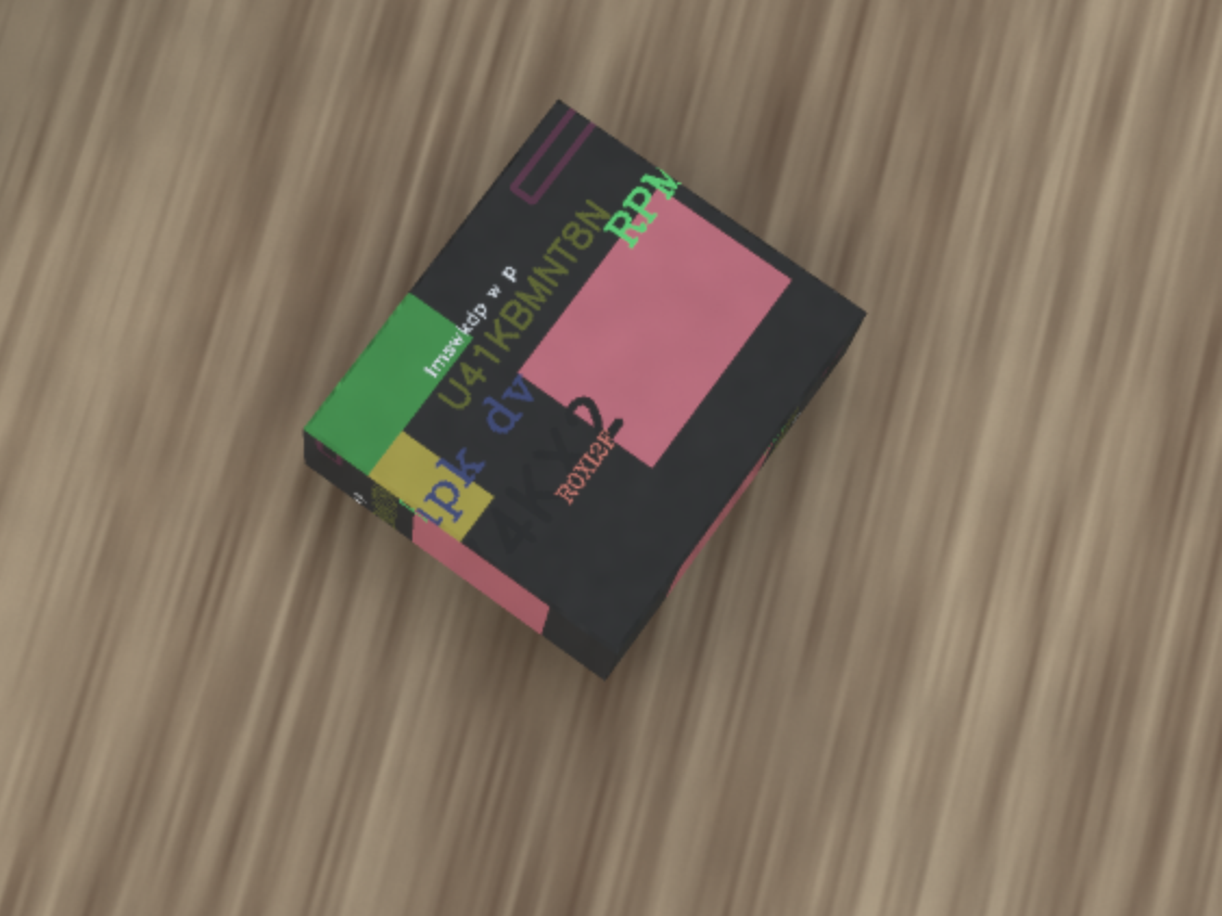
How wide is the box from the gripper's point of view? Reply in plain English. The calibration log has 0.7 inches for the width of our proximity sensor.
2.8 inches wide.
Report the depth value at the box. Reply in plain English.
Approximately 23.5 inches.
